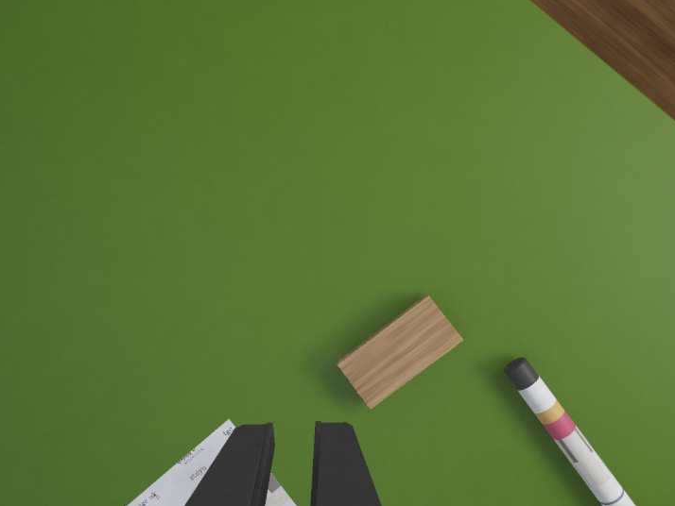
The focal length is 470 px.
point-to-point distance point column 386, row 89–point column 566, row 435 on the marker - 25.9 centimetres
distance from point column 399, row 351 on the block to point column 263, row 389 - 10.3 centimetres
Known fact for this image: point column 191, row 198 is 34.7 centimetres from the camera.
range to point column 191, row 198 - 34.7 centimetres
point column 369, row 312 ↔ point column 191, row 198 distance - 15.5 centimetres
